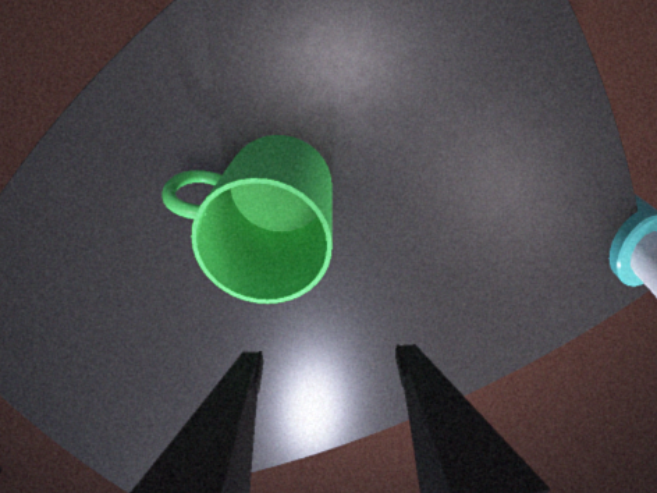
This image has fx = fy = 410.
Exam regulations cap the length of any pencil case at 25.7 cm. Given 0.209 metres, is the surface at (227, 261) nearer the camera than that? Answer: no
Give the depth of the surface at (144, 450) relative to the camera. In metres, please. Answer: 0.574
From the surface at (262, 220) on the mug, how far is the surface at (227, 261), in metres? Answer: 0.076
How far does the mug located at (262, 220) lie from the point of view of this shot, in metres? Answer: 0.365
